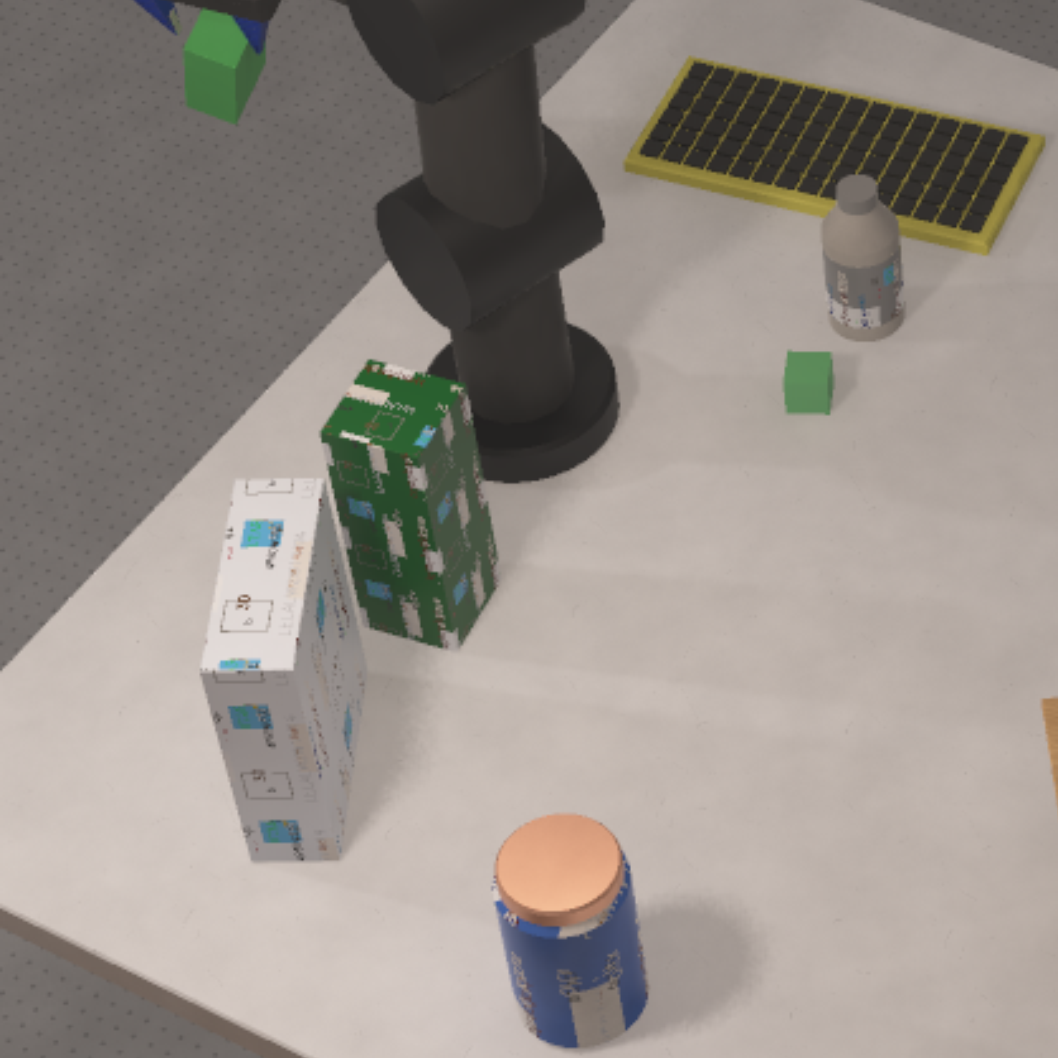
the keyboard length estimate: 0.3 metres
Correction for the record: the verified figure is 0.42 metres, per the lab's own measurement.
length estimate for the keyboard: 0.42 metres
